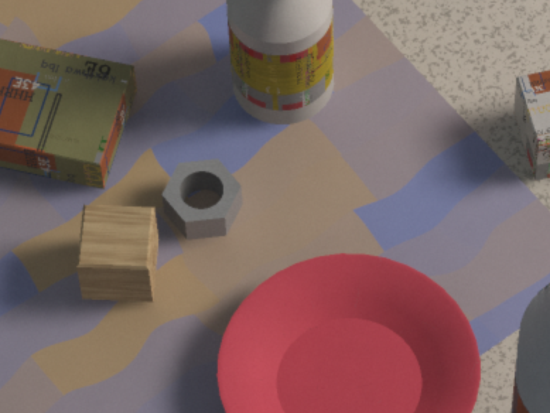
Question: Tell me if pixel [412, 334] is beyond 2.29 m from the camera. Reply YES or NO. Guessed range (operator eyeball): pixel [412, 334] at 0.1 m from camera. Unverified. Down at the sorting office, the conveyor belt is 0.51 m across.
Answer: NO

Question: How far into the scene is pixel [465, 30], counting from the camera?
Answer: 1.68 m

